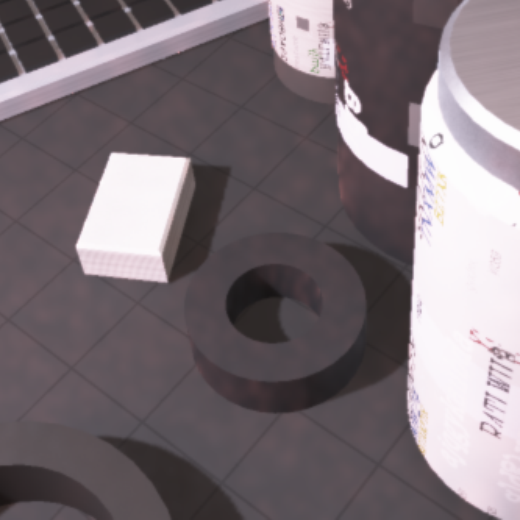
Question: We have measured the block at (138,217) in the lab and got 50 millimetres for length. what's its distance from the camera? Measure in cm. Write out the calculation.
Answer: Real span = 5.0 cm (given)
Edges: (118, 277), (153, 156)
Apparent span = sqrt((153 - 118)**2 + (277 - 156)**2) = 126 px
Focal length ~ 980 px
Distance = focal length * real span / apparent span = 980 * 5.0 / 126 = 38.9 cm
